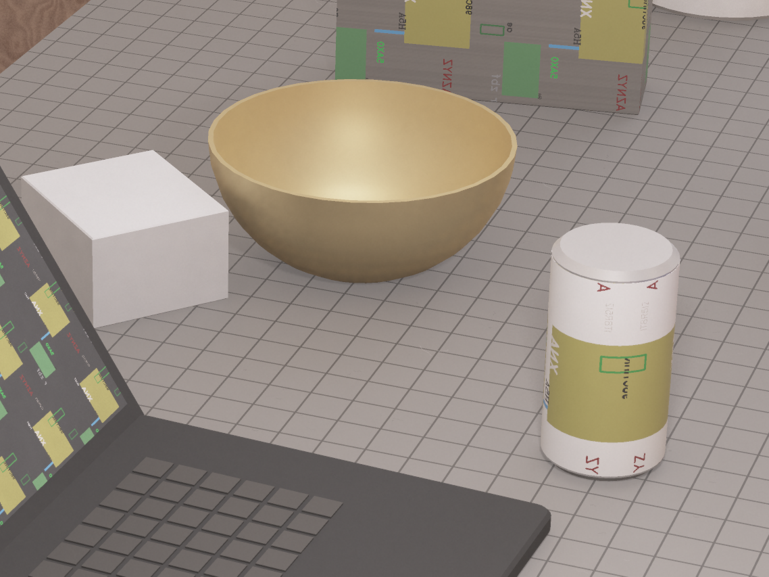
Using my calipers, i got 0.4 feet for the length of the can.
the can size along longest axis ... 0.4 feet.
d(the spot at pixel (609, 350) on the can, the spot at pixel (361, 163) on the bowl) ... 1.1 feet.
